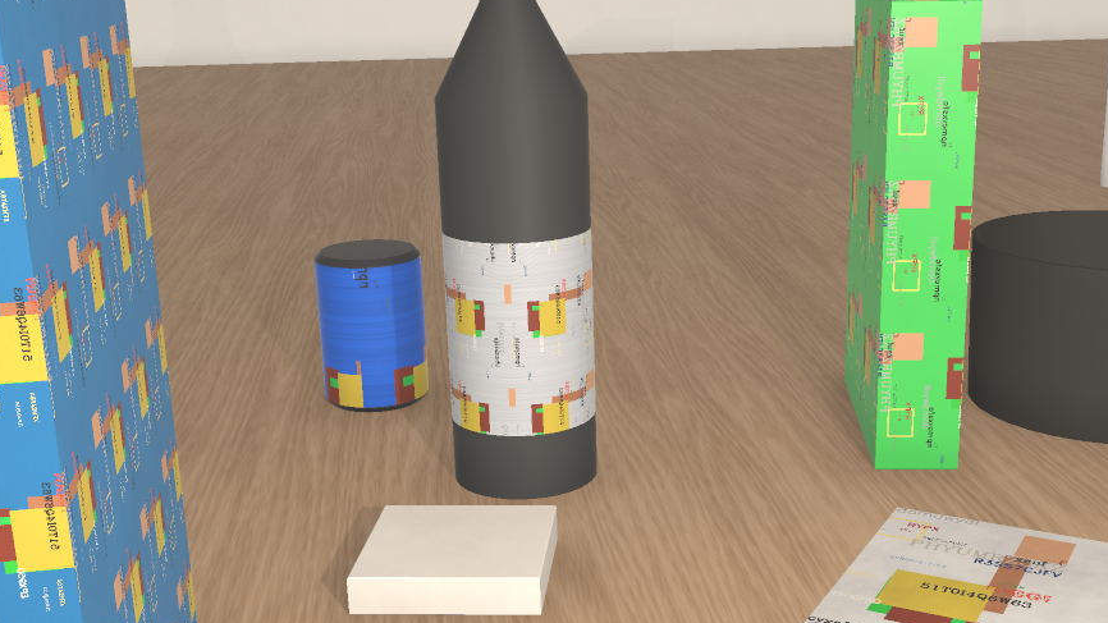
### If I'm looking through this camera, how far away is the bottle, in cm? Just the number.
79

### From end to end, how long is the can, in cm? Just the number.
12.2

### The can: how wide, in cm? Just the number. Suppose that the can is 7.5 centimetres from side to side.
7.5

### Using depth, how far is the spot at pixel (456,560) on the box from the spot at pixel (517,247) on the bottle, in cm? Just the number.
19.2

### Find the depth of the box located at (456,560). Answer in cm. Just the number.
73.2

